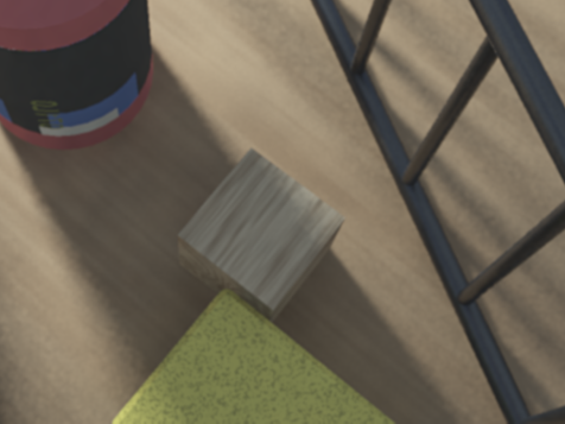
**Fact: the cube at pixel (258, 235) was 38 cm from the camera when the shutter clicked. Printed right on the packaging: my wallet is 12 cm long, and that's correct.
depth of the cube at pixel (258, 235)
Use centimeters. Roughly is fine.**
38

